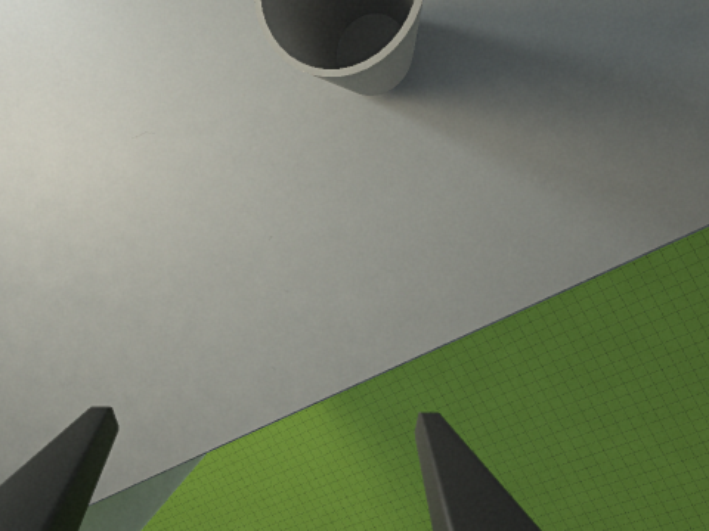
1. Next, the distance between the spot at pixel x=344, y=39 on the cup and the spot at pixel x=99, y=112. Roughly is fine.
about 19 cm
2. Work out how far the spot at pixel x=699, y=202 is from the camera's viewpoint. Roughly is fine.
about 28 cm
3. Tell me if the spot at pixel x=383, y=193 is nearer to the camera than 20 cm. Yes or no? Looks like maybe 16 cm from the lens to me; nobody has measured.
no
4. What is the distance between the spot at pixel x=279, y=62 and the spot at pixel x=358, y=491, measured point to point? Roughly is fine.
about 130 cm
